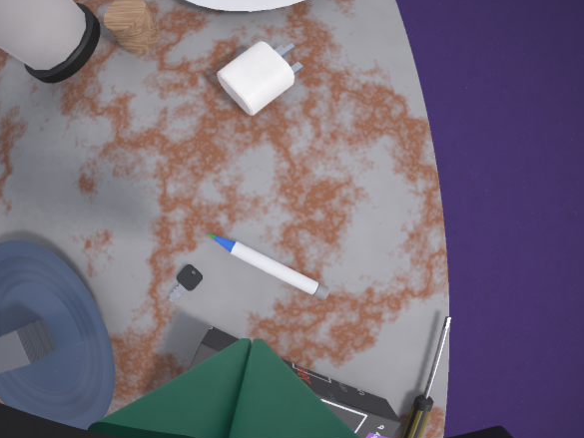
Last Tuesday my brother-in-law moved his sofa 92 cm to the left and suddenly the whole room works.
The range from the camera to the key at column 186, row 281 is 26 cm.
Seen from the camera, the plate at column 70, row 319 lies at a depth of 25.2 cm.
